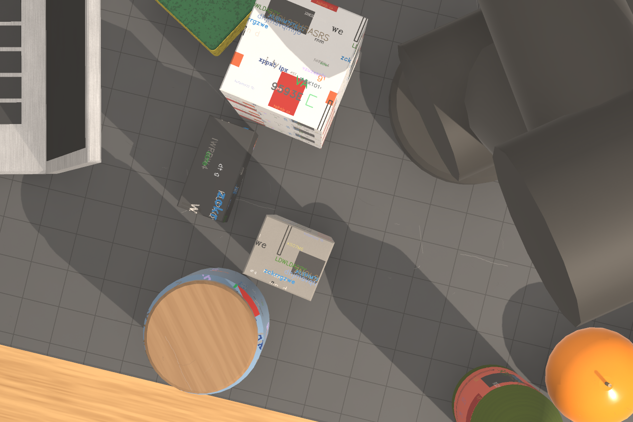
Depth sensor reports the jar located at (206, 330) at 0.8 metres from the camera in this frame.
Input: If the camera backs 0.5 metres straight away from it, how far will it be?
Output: 1.3 metres
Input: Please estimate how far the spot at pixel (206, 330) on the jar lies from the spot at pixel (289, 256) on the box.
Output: About 0.09 metres
